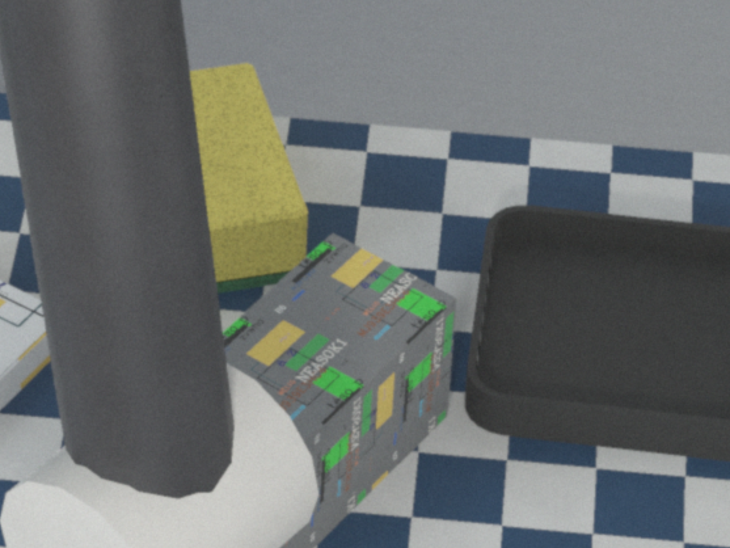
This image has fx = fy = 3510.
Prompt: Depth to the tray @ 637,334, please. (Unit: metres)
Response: 1.488 meters

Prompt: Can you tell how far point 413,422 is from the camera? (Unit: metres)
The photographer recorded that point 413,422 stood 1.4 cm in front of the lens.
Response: 1.4 cm can't be right. It looks like about 1.424 meters.

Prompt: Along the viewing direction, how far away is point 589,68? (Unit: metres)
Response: 3.082 meters

